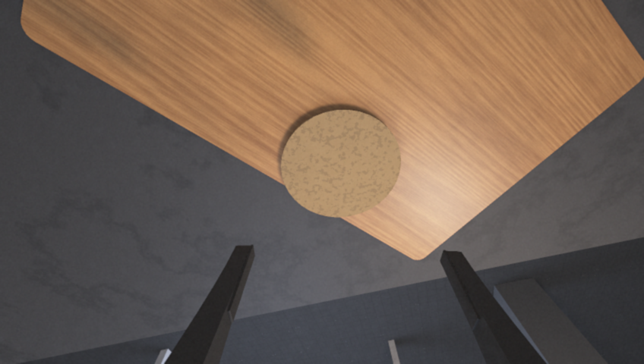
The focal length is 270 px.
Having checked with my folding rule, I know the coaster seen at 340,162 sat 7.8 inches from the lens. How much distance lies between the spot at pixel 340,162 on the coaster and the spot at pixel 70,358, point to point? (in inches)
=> 85.9 inches.
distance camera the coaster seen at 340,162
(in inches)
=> 7.8 inches.
